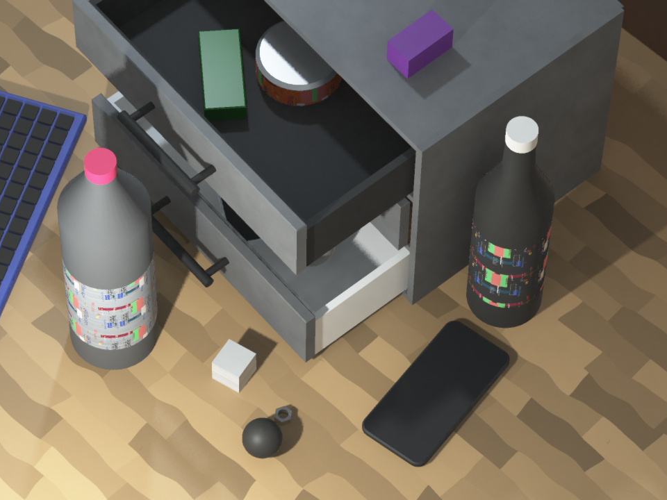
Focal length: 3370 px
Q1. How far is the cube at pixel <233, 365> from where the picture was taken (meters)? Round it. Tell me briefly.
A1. The camera is 3.3 m from the cube at pixel <233, 365>.

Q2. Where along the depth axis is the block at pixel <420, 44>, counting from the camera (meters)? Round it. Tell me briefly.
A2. Maybe 3.2 m.

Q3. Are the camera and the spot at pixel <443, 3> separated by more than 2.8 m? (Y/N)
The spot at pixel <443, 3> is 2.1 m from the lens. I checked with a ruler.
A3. N

